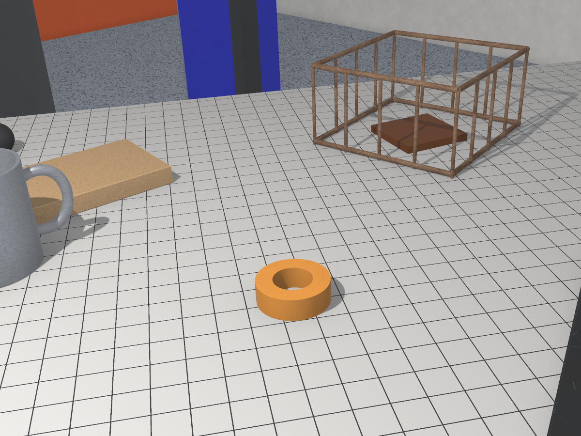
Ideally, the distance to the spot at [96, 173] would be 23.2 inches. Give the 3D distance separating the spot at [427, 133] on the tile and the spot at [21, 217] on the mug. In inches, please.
My estimate is 18.7 inches.
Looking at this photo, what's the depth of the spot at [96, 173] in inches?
Its depth is about 29.1 inches.
